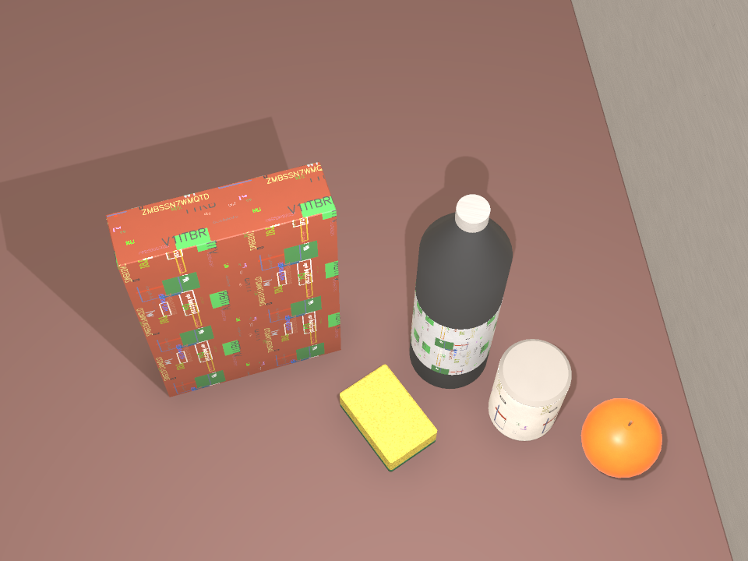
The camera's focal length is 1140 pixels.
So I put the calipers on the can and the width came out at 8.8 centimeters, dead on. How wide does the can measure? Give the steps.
True size = 8.8 cm (your figure)
No estimate is needed, so the answer is 8.8 cm.
